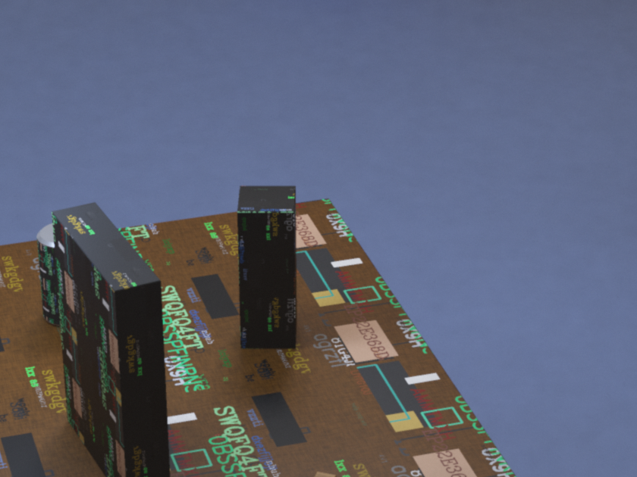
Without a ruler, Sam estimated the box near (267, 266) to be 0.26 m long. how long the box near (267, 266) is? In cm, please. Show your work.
Distance: about 255.5 cm
Endpoints: (266, 186), (267, 348)
Span in the image = sqrt((267 - 266)^2 + (348 - 186)^2) = 162 px
Focal length: about 2070 px
Real span = distance * span in the image / focal length = 255.5 * 162 / 2070 = 20.0 cm
